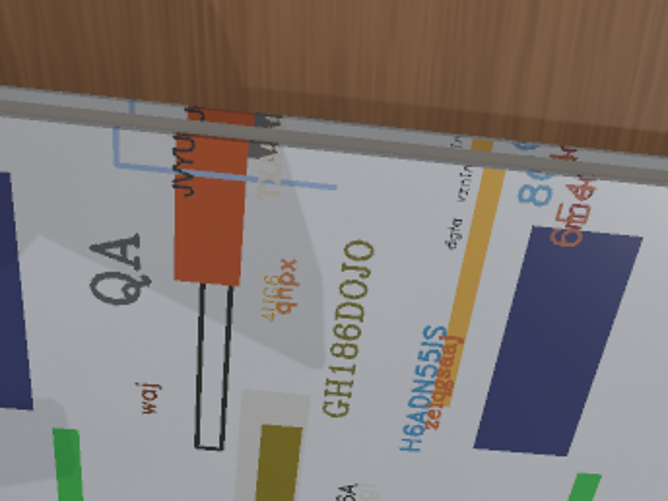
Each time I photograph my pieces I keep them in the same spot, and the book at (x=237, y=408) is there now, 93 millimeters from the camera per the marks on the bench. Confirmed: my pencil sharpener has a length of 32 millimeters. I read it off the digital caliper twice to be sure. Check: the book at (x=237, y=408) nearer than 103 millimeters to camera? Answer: yes
